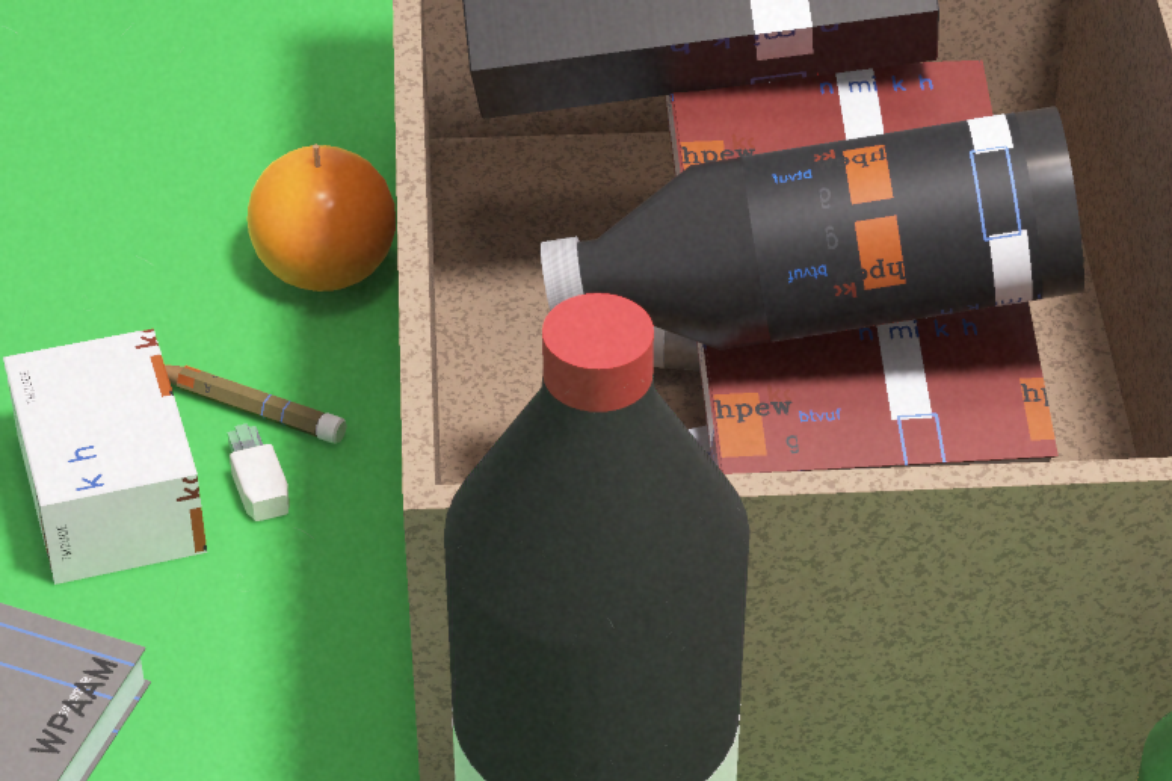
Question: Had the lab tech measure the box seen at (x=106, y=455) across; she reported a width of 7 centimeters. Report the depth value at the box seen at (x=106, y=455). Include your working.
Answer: True size ~ 7.0 cm (from the question)
Edge pixels: (28, 471), (185, 438)
Apparent size = sqrt((185 - 28)**2 + (471 - 438)**2) = 160 px
Focal length ~ 3080 px
Distance = focal length * true size / apparent size = 3080 * 7.0 / 160 = 134.8 cm
